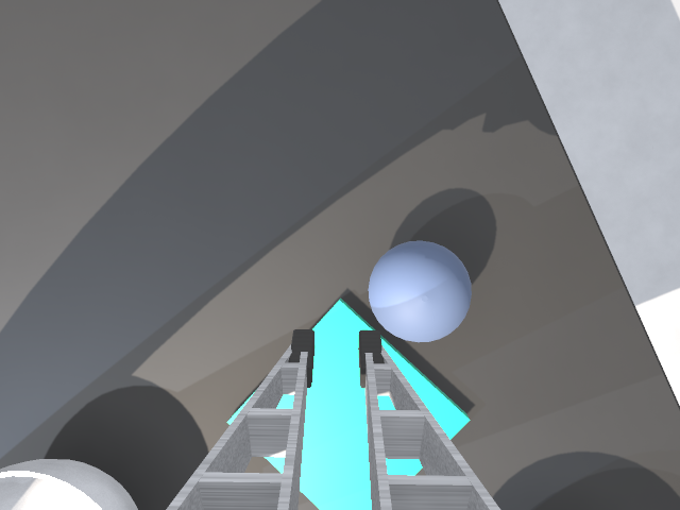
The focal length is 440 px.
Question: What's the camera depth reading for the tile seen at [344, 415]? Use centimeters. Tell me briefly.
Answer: About 27.4 centimeters.

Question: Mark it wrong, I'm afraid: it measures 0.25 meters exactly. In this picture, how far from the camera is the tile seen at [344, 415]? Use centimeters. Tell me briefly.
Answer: 25 centimeters, going by the figure you gave.

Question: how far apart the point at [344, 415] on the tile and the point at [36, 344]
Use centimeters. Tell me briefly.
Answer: It comes to 19.7 centimeters.

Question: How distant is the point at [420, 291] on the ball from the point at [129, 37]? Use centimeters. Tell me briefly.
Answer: It comes to 22.4 centimeters.

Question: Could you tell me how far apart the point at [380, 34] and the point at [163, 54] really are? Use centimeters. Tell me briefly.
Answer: I get 12.7 centimeters.

